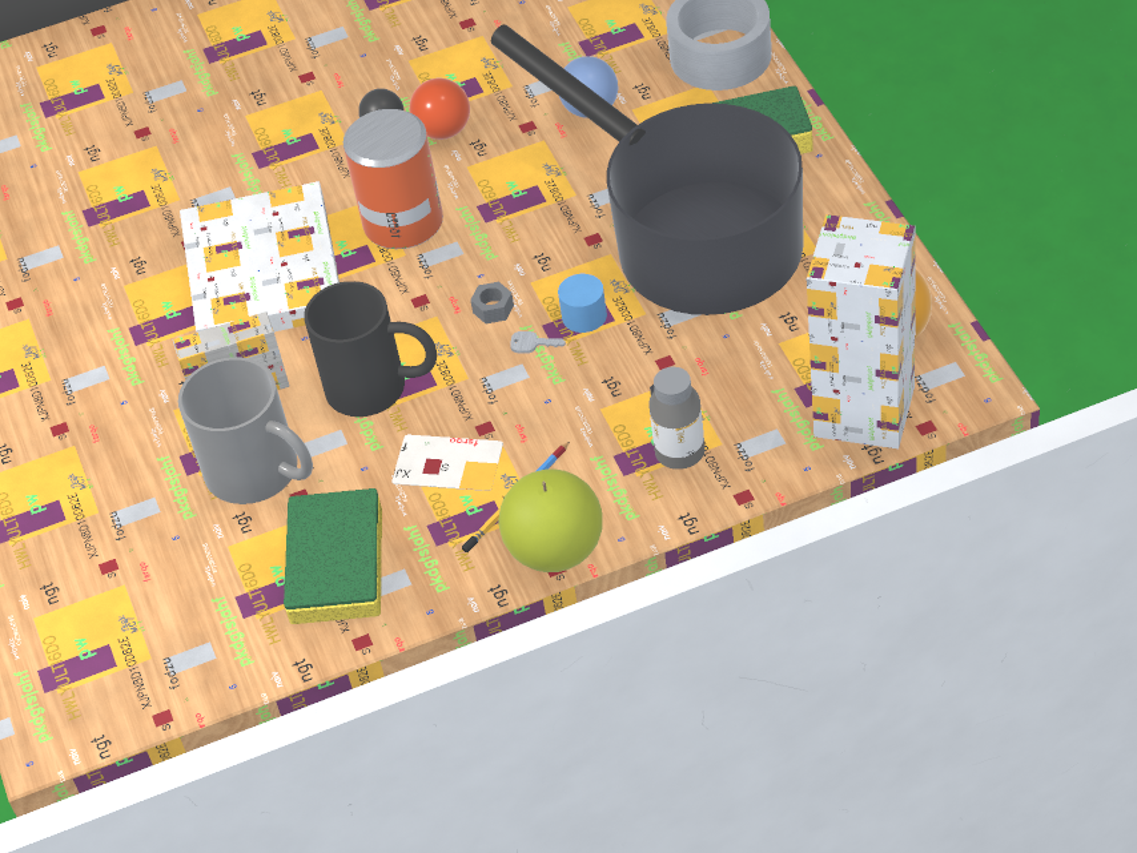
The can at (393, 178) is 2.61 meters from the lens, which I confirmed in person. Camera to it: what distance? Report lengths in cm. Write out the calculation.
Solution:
Distance = 261.0 cm (given)
There's nothing to calculate: the depth is 261.0 cm.
